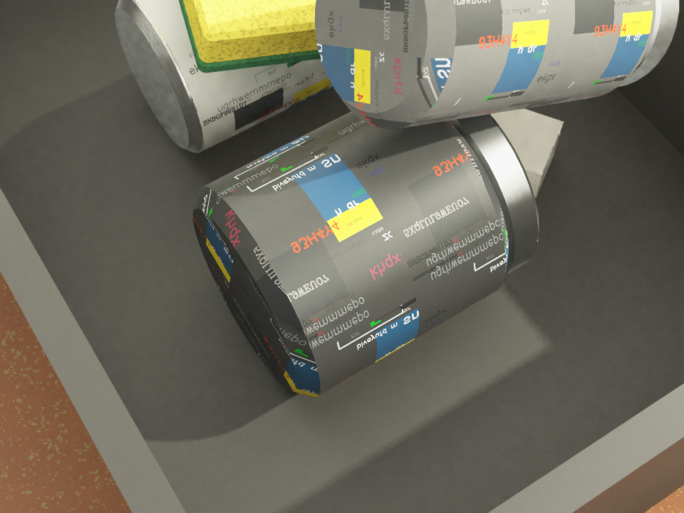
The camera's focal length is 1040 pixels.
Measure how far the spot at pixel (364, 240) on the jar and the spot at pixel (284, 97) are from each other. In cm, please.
It comes to 11.9 centimetres.
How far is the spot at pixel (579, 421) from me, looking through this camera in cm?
That's 41.5 centimetres.
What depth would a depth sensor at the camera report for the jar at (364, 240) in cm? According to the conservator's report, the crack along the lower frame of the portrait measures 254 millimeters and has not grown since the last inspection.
35.9 centimetres.
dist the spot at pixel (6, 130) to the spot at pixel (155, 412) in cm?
My estimate is 16.1 centimetres.
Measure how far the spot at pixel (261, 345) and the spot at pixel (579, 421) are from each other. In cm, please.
About 13 centimetres apart.
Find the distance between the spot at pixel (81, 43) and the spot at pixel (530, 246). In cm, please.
That's roughly 25.1 centimetres.
